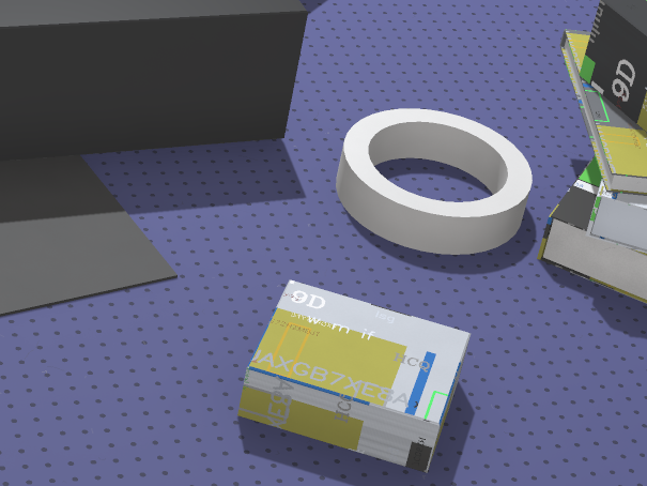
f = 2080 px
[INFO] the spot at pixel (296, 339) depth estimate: 37.4 in
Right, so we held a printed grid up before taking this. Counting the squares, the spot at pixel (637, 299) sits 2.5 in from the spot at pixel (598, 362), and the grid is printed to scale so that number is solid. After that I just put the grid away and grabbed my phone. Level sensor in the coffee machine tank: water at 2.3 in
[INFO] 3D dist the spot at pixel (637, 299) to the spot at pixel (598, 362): 2.5 in
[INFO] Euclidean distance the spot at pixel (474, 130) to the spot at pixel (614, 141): 3.8 in
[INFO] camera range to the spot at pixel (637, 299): 42.4 in
